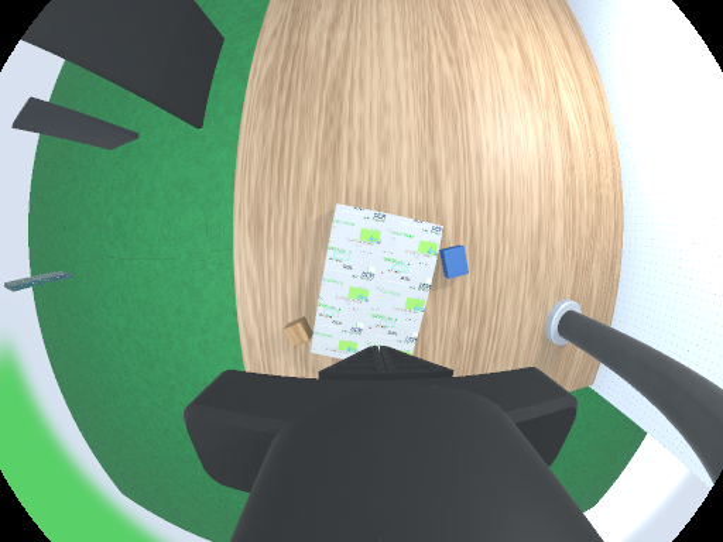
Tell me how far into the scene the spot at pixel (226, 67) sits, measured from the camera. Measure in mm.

about 1059 millimeters

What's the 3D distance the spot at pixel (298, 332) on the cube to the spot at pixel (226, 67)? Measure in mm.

about 1669 millimeters

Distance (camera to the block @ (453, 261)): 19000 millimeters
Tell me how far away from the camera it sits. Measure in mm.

About 356 millimeters, going by the photo. Is 19000 millimeters a typo?

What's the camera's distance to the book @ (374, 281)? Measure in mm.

about 353 millimeters

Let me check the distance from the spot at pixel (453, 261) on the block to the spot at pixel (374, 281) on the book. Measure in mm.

about 119 millimeters

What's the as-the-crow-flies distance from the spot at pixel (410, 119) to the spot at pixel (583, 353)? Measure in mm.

about 600 millimeters

